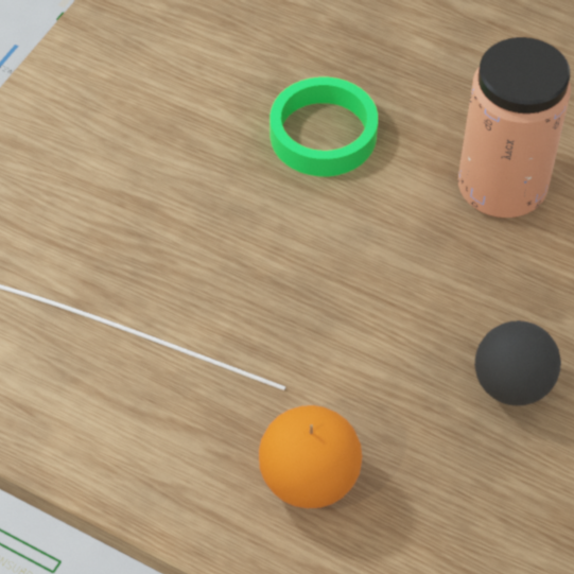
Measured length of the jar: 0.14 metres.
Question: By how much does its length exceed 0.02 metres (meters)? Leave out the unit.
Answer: 0.12

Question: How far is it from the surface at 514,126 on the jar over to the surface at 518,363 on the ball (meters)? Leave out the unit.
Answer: 0.173

